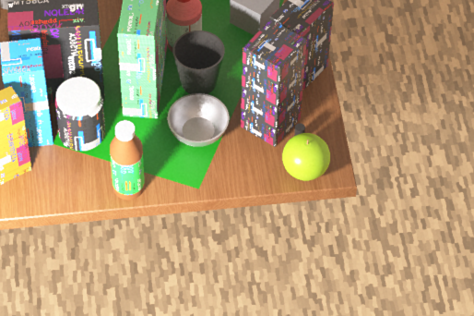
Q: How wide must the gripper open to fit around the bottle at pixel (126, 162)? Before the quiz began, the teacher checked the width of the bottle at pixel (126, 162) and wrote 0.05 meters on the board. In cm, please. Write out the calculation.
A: Physical size = 5.0 cm (as stated)
There's nothing to calculate: the width is 5.0 cm.
